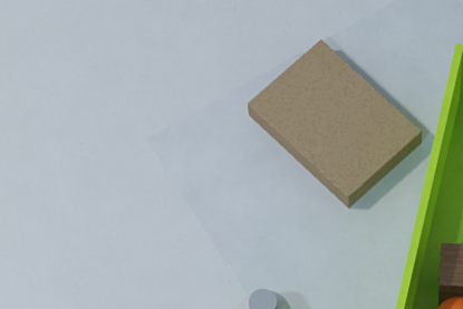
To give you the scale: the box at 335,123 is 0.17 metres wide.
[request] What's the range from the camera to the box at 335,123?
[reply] about 3.09 metres
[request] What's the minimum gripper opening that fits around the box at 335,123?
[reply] 0.17 metres
